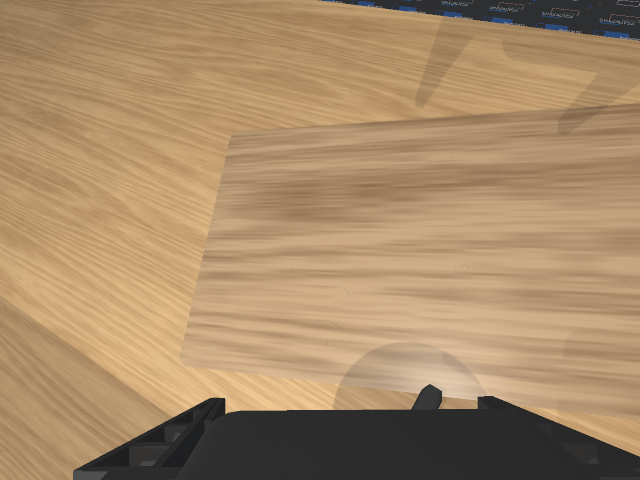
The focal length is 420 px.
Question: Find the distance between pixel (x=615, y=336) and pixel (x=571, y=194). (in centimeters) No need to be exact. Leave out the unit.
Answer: 10

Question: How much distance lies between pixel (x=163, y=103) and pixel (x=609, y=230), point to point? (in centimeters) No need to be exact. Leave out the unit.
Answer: 45

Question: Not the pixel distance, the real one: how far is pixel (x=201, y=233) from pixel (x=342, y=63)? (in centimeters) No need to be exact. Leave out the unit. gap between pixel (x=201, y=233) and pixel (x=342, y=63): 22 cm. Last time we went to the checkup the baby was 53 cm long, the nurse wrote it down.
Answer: 22

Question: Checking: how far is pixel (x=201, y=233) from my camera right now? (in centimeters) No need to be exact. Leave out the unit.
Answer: 40

